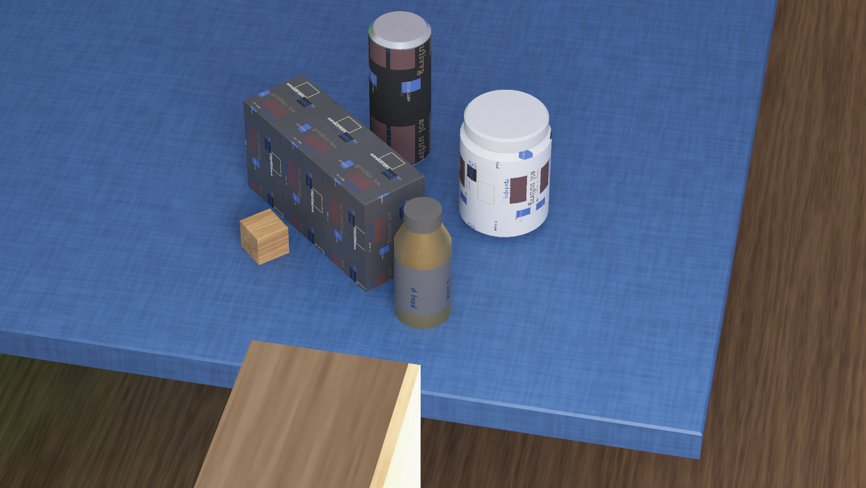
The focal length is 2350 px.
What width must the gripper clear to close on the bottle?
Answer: 0.04 meters
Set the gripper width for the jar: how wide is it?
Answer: 0.07 meters
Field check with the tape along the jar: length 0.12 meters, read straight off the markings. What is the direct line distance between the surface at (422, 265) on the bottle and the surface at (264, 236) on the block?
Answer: 0.15 meters
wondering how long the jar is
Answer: 0.12 meters
